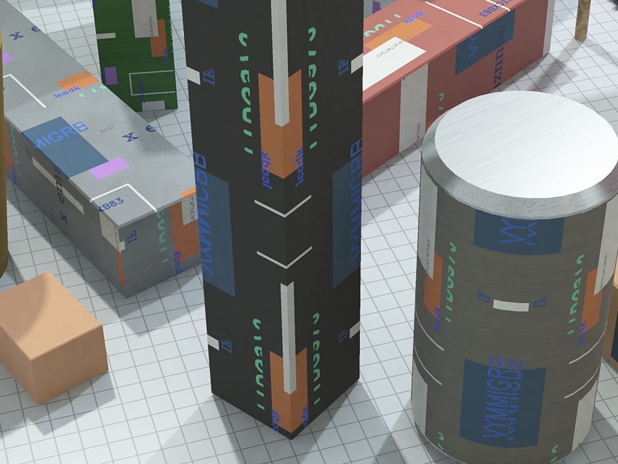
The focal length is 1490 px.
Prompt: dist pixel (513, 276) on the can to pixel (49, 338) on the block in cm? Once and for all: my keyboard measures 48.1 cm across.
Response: 18.1 centimeters

